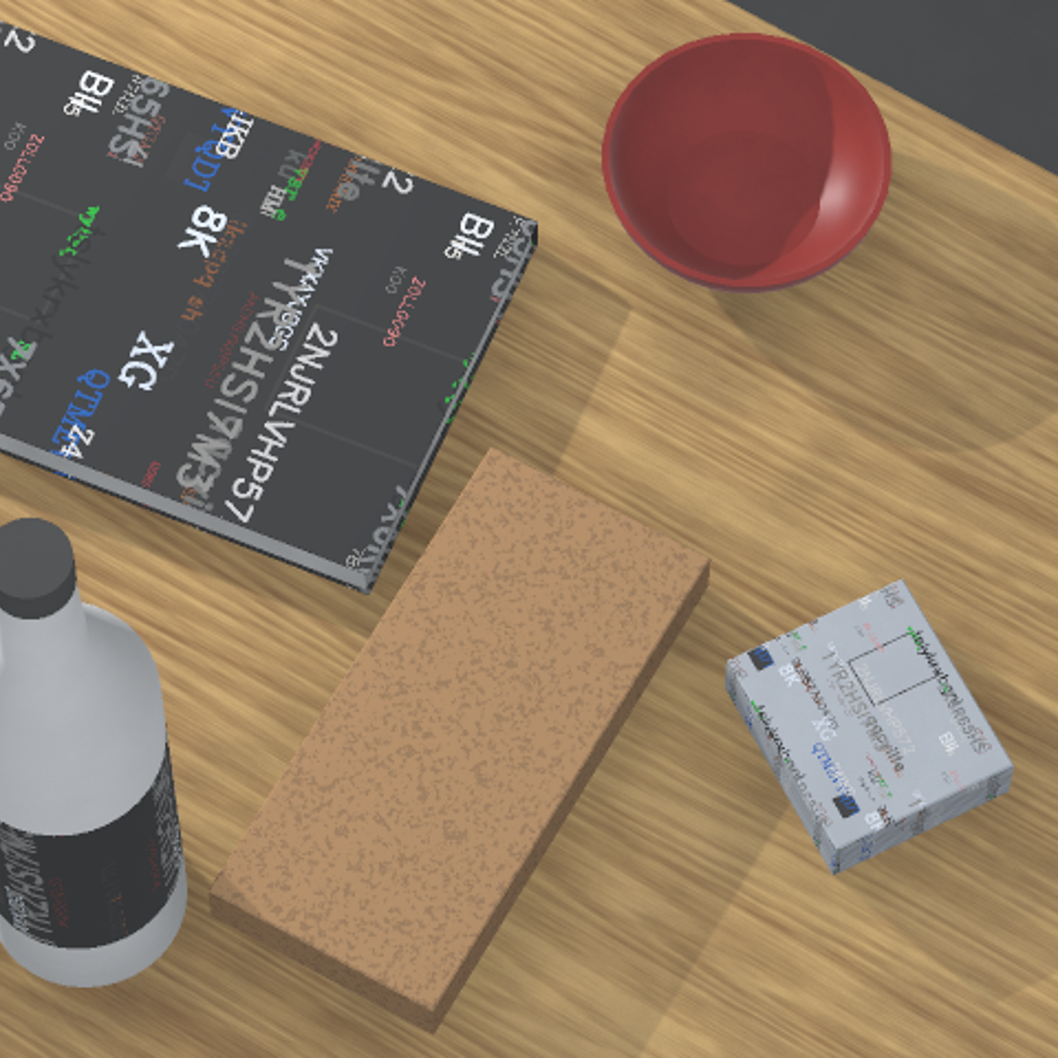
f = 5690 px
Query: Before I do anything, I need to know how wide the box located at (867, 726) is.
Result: 8 cm
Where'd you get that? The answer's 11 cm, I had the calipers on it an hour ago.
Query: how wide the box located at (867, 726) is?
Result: 11 cm
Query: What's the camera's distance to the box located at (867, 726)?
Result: 299 cm
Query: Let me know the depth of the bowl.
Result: 317 cm
